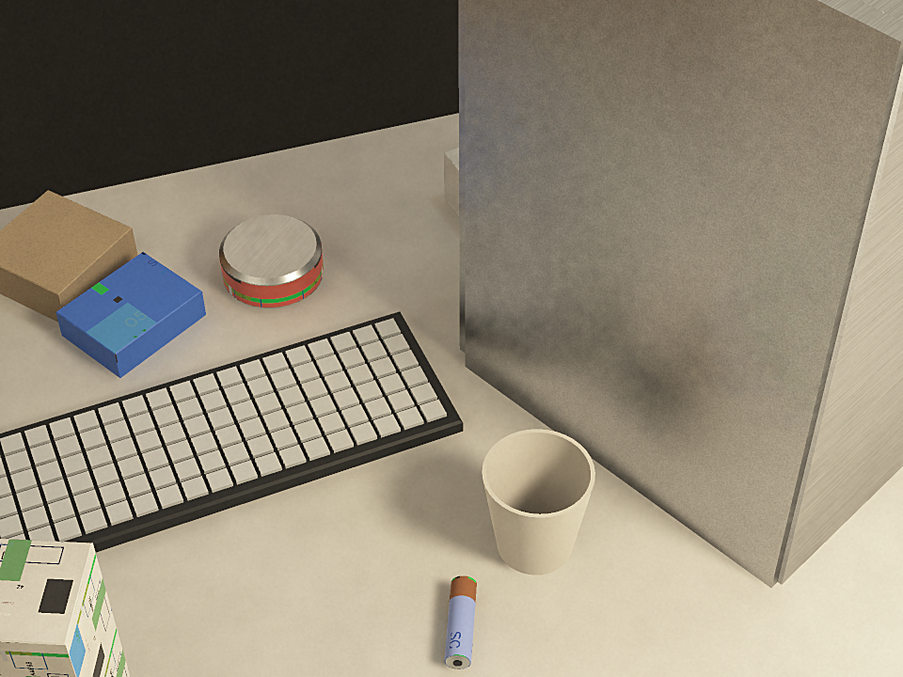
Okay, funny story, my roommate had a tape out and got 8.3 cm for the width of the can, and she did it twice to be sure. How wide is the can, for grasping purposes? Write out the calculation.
Real size ≈ 8.3 cm (your figure)
So the width is 8.3 cm.
